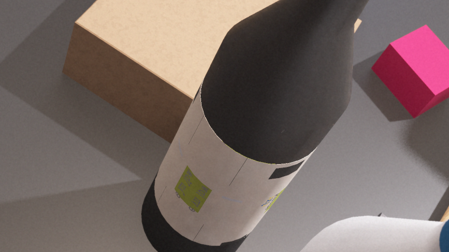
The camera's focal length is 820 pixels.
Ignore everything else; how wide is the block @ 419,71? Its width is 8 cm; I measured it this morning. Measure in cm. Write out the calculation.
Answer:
Actual size ≈ 8.0 cm (as stated)
Answer: 8.0 cm
